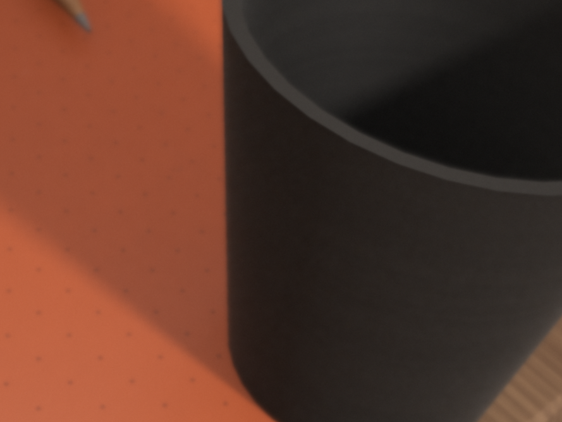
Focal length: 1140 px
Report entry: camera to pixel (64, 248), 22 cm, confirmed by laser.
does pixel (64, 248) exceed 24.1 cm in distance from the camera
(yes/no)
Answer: No.
